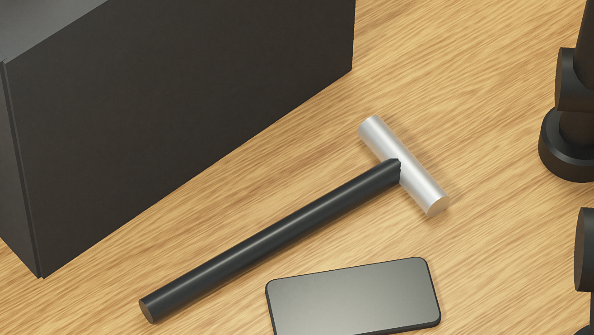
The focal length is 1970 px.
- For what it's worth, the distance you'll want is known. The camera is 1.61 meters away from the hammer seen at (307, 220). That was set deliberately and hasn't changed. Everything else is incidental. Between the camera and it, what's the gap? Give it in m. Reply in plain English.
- That's given as 1.61 meters.
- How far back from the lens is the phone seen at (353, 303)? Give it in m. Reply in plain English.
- It's 1.58 meters away.
